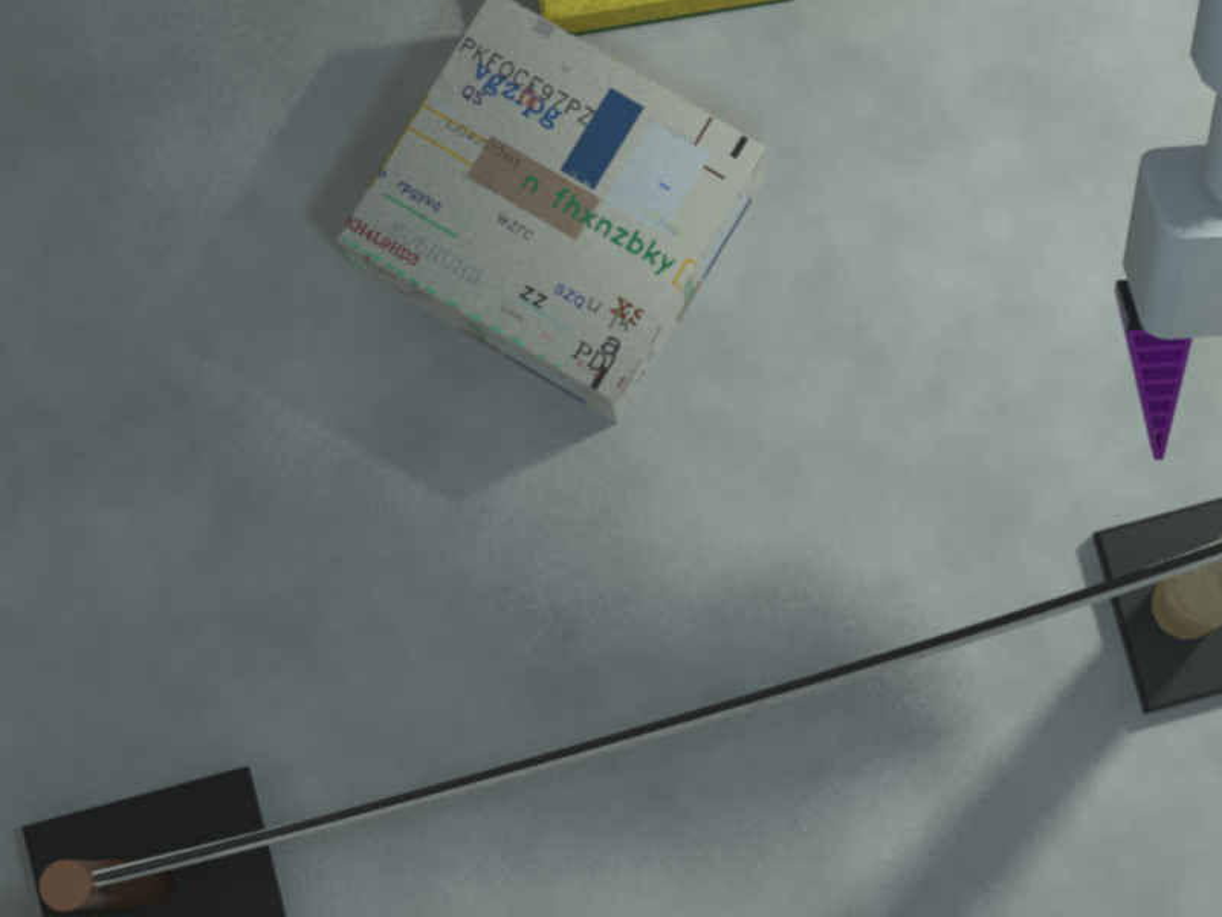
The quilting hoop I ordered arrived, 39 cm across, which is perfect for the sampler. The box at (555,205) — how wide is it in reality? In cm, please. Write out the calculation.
Distance ≈ 141.2 cm
Edges: (412, 120), (697, 288)
Apparent size = √((697 - 412)² + (288 - 120)²) = 331 px
Focal length ≈ 3340 px
Physical size = distance × apparent size / focal length = 141.2 × 331 / 3340 = 14.0 cm
